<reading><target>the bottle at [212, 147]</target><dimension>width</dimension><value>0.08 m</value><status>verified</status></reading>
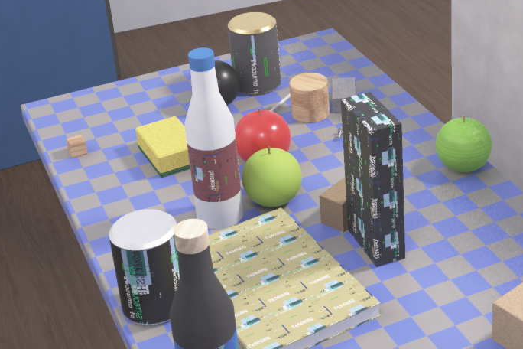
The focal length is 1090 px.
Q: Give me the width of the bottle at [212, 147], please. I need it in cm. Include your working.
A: Actual size = 8.0 cm (as stated)
There's nothing to calculate: the width is 8.0 cm.
